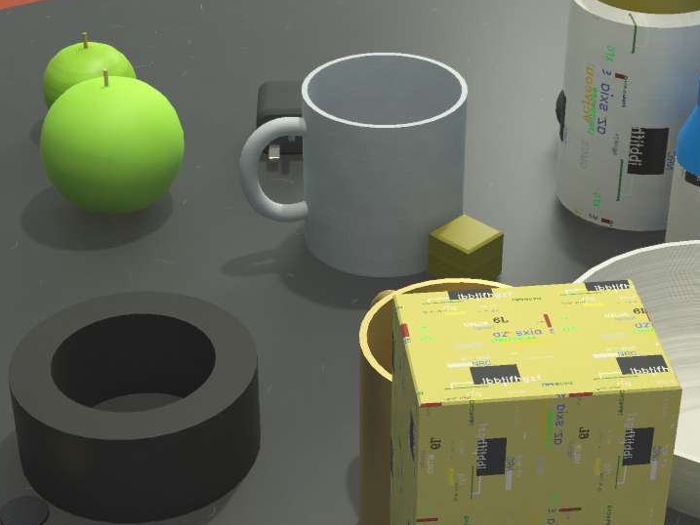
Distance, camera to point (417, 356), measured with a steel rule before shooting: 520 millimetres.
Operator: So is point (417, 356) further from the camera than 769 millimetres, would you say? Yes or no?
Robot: no
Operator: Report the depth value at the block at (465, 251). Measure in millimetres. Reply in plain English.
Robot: That's 804 millimetres.
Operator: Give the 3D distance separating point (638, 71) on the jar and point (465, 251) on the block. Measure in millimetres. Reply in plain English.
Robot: I get 126 millimetres.
